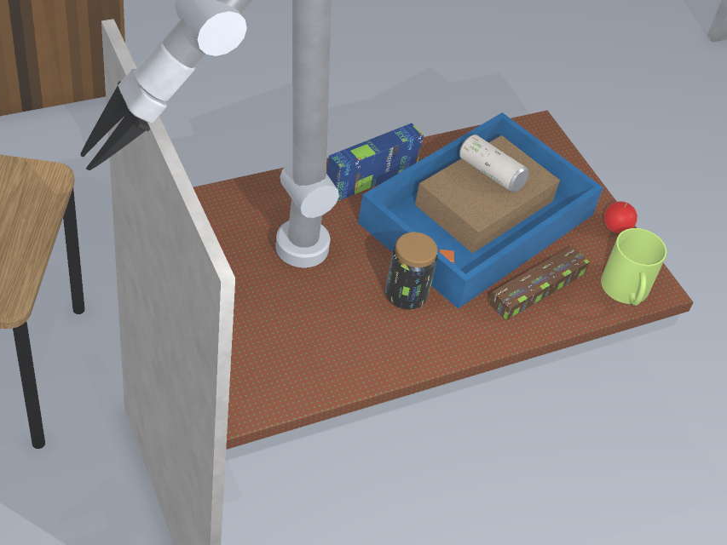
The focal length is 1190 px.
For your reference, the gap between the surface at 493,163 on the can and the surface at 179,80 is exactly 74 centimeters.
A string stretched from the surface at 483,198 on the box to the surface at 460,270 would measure 20 centimeters.
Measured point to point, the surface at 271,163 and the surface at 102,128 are 153 centimeters apart.
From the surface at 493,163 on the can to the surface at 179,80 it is 74 centimeters.
